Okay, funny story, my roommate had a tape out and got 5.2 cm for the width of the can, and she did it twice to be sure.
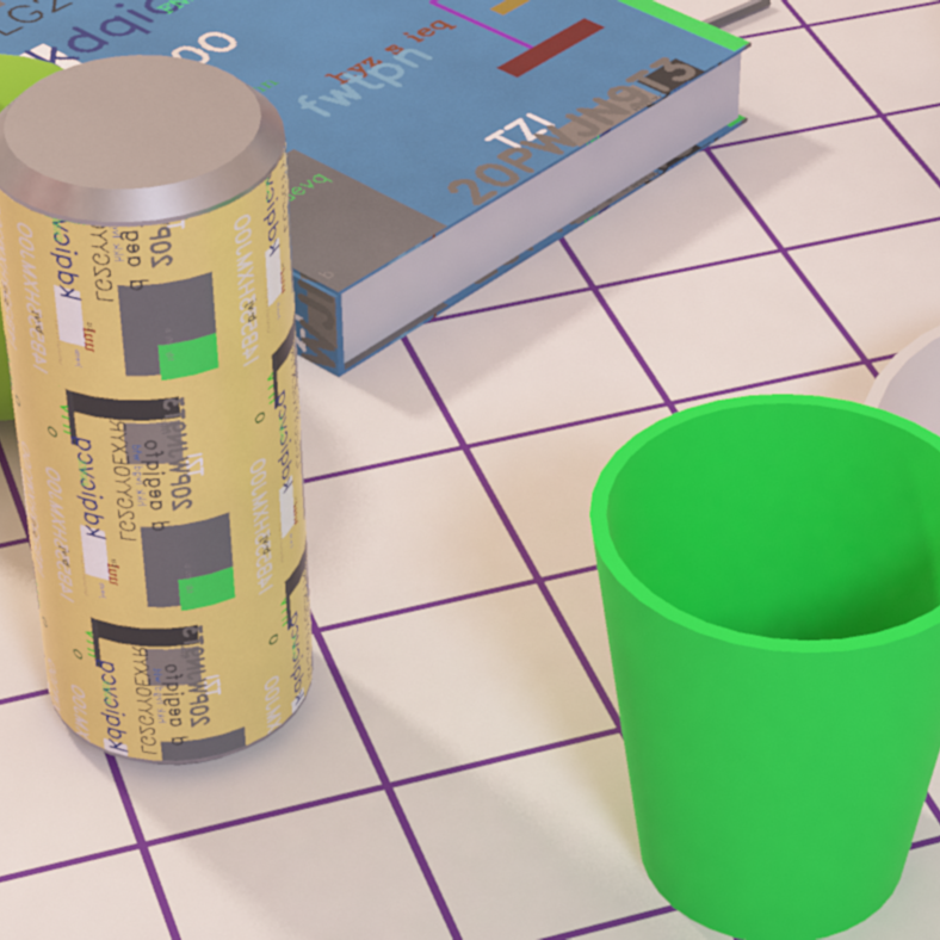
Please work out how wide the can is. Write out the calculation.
Physical size = 5.2 cm (from the question)
Answer: 5.2 cm
